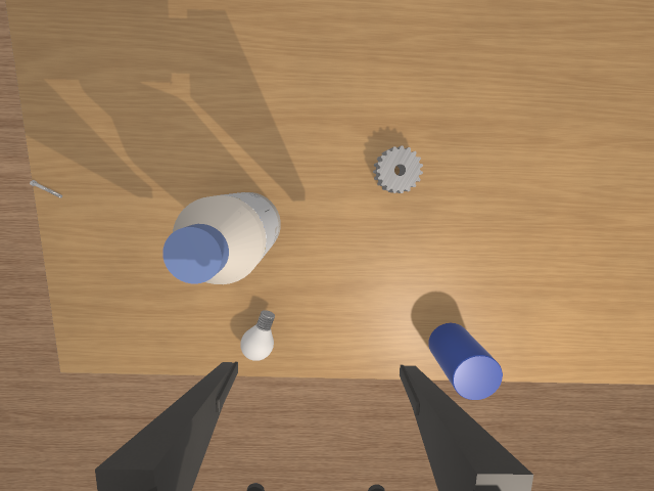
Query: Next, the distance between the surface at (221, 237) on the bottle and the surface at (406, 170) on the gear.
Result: 164 millimeters
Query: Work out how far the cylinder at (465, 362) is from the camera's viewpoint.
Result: 253 millimeters
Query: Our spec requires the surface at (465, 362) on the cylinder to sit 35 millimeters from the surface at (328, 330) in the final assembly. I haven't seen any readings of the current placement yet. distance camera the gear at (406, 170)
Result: 260 millimeters
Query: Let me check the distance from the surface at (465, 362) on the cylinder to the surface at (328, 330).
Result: 125 millimeters
